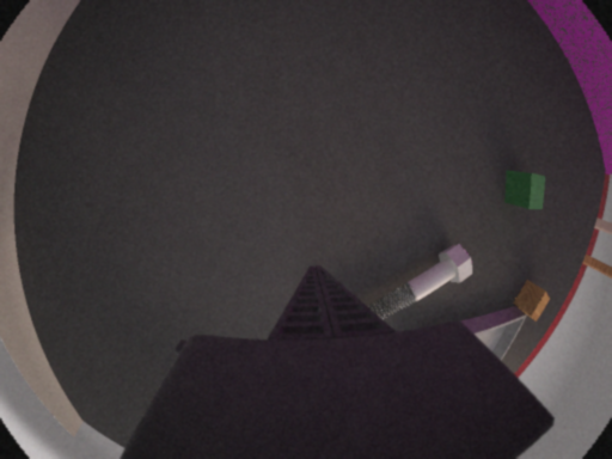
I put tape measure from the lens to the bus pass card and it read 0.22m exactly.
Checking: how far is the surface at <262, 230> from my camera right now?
The distance from the camera to the surface at <262, 230> is 0.172m.
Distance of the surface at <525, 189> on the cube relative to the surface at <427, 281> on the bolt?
The distance from the surface at <427, 281> on the bolt to the surface at <525, 189> on the cube is 0.15m.
